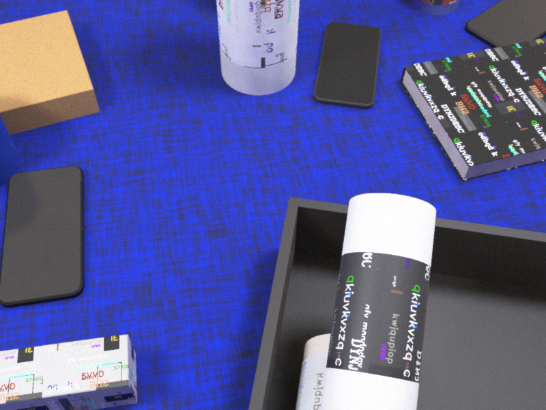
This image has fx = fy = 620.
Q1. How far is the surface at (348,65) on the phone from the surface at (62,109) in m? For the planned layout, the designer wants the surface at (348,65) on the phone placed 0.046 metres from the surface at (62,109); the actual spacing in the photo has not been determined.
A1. ~0.328 metres

